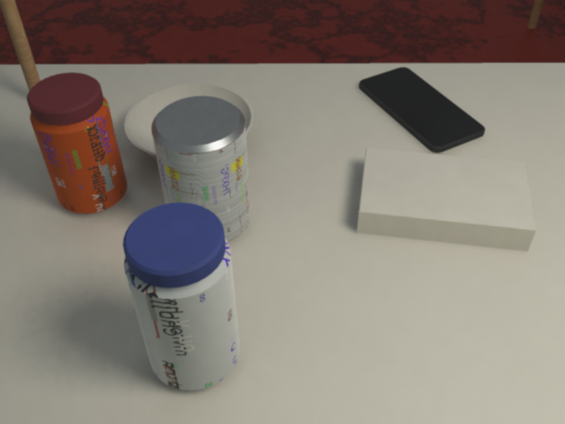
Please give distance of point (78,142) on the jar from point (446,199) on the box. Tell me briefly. I get 31.5 centimetres.
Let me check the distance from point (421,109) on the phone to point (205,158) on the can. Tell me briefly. Looks like 29.7 centimetres.
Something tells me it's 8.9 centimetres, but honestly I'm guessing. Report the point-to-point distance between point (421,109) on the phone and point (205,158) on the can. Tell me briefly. The distance is about 29.7 centimetres.
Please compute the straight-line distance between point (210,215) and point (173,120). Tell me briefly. Roughly 13.4 centimetres.
